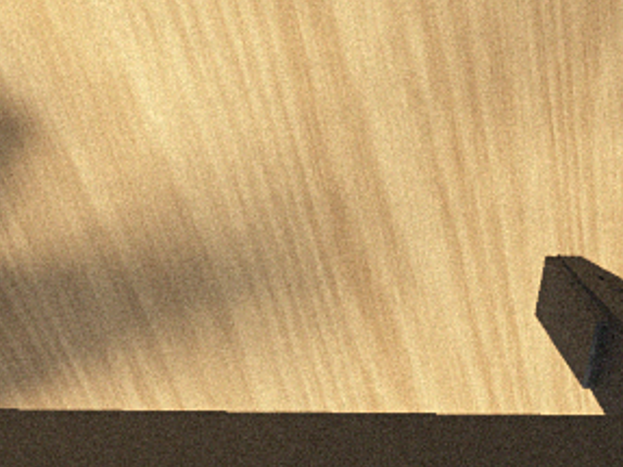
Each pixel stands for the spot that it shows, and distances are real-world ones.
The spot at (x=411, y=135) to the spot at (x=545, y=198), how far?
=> 5.4 centimeters
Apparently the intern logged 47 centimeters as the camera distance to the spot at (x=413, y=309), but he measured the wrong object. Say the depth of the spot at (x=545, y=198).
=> 28 centimeters
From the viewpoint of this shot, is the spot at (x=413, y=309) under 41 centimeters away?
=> yes
